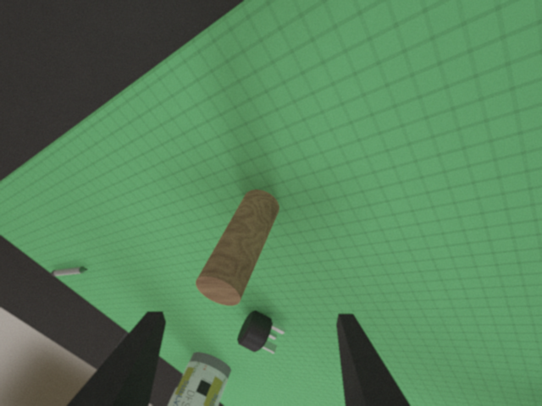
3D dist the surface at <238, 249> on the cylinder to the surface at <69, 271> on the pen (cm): 35
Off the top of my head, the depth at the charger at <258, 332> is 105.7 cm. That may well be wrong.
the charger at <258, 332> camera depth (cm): 32.4
